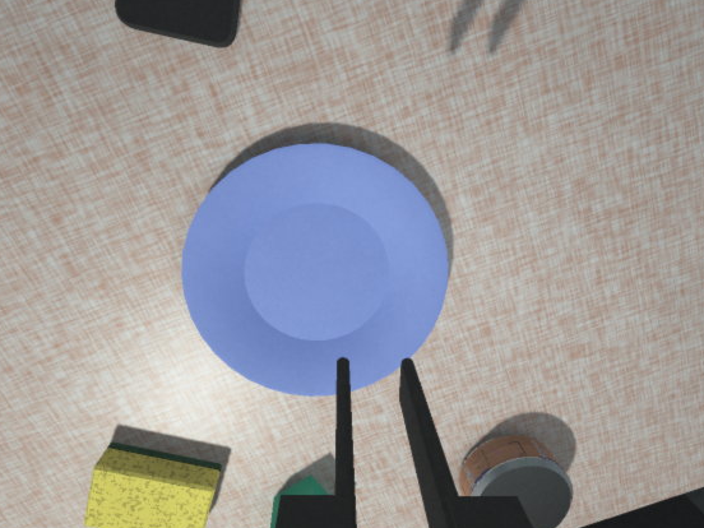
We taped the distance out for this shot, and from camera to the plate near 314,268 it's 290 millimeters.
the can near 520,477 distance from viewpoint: 318 millimeters.
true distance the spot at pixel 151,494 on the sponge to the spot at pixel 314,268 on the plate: 203 millimeters.
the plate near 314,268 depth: 290 millimeters.
